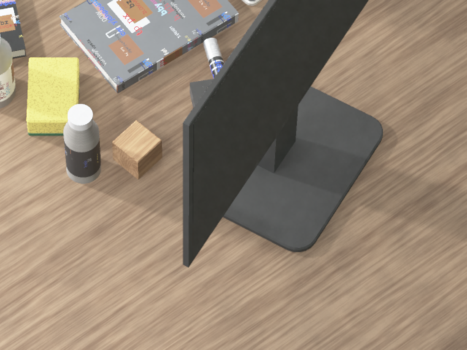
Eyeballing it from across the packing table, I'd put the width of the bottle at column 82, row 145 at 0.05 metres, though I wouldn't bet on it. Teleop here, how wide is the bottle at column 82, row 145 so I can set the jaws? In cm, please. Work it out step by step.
Depth ≈ 301.0 cm
Endpoints: (64, 145), (99, 142)
Size in the image = √((99 - 64)² + (145 - 142)²) = 35 px
Focal length ≈ 2470 px
True size = depth · size in the image / focal length = 301.0 · 35 / 2470 = 4.3 cm
